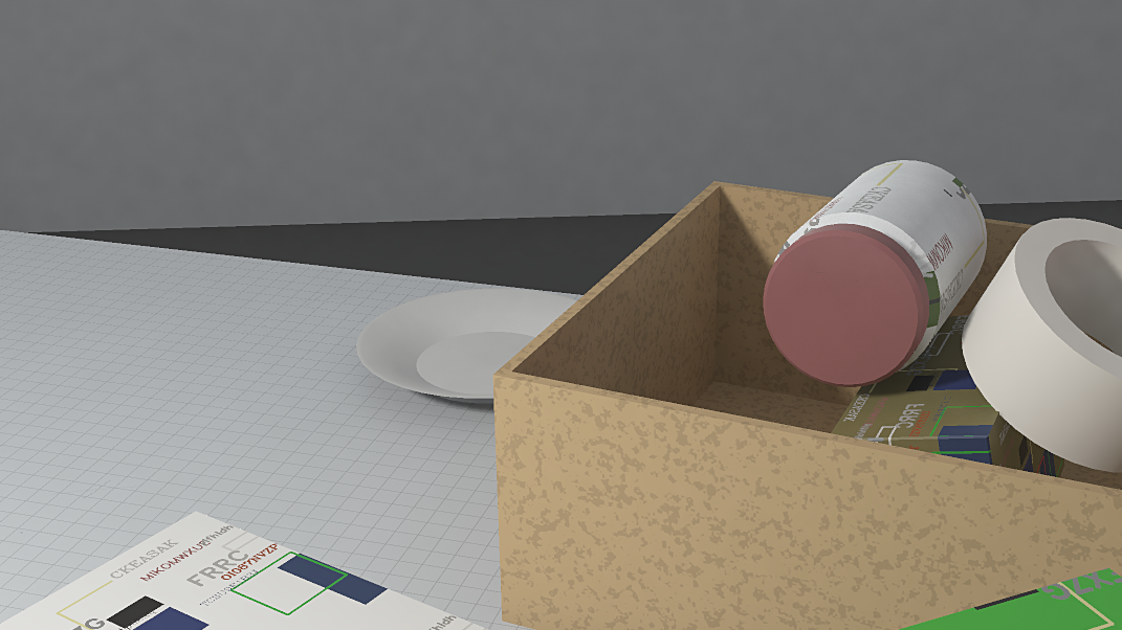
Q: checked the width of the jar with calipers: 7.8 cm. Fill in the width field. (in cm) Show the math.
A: Real size = 7.8 cm (given)
No estimate is needed, so the answer is 7.8 cm.
